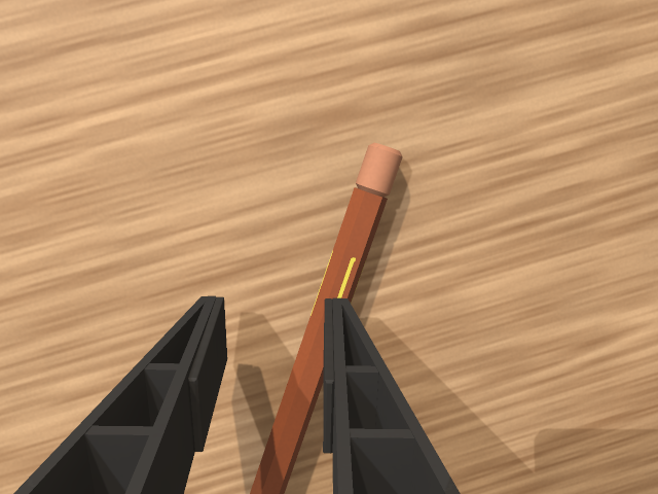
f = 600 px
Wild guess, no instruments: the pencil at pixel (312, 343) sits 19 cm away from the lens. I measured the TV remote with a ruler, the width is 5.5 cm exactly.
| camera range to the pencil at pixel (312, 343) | 14.2 cm |
